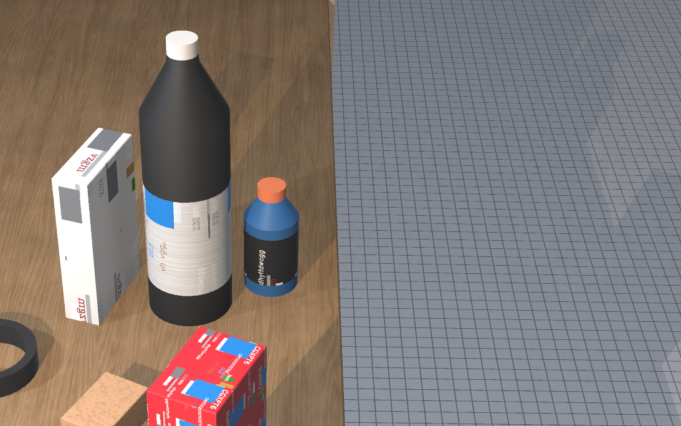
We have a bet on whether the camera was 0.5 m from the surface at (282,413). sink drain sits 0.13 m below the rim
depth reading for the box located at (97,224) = 1.3 m
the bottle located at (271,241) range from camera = 1.4 m
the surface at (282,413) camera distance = 1.3 m
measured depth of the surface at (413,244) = 2.6 m
